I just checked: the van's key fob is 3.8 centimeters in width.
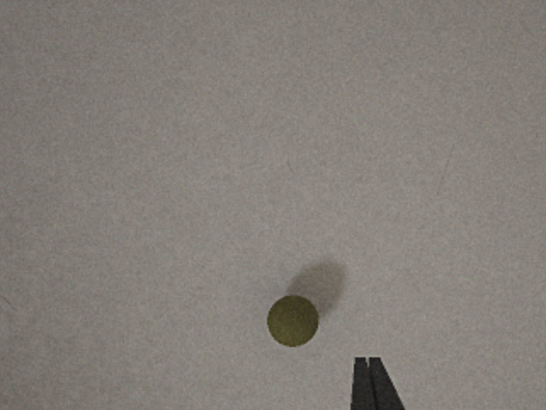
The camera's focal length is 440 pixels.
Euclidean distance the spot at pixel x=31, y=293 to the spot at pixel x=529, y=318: 40.7 centimeters
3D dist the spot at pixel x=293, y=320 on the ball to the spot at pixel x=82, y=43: 25.7 centimeters
